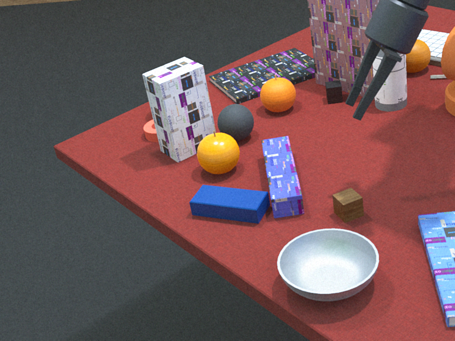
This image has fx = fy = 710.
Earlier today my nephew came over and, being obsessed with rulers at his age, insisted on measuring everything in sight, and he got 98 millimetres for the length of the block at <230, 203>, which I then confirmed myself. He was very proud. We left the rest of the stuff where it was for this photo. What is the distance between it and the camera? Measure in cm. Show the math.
Real size = 9.8 cm, as given
Edge pixels: (191, 199), (267, 208)
Size in pixels = sqrt((267 - 191)^2 + (208 - 199)^2) = 77 px
Distance from the camera = focal length * real size / size in pixels = 710 * 9.8 / 77 = 90.4 cm
